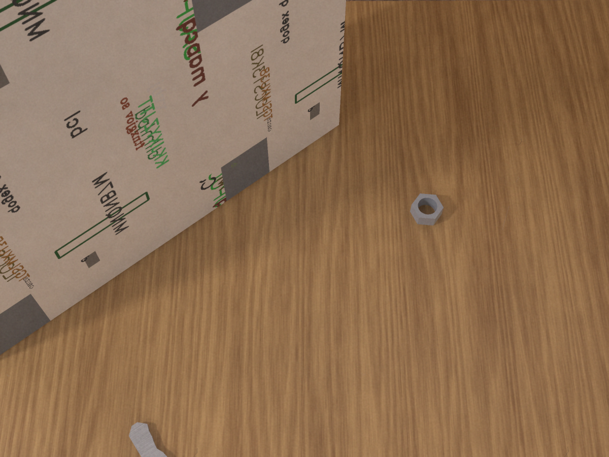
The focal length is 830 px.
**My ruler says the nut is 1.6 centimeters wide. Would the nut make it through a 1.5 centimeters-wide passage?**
No

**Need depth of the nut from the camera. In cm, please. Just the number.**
43.7

